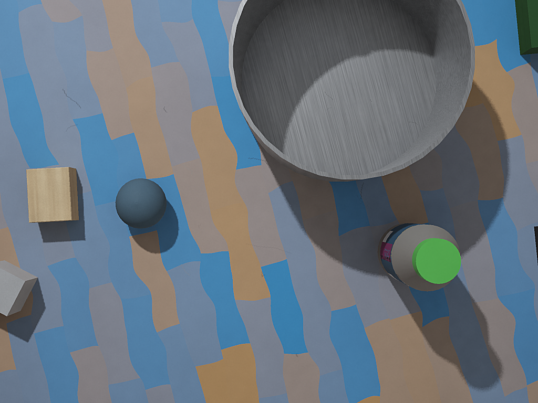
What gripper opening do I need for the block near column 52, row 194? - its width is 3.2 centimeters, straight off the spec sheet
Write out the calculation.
True size = 3.2 cm, as given
Answer: 3.2 cm
